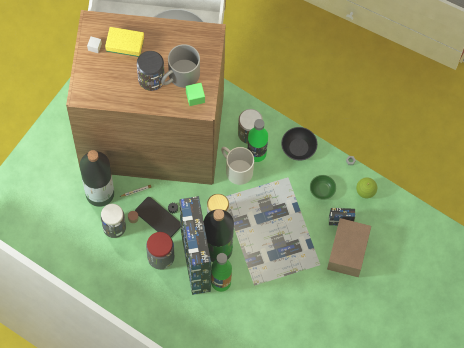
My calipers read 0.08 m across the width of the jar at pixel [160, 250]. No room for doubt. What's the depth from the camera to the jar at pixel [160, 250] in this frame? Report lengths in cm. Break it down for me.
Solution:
Real span ≈ 8.0 cm (given)
Edges: (146, 250), (174, 250)
Span in the image = 174 - 146 = 28 px
Focal length ≈ 1500 px
Depth = focal length * real span / span in the image = 1500 * 8.0 / 28 = 428.6 cm
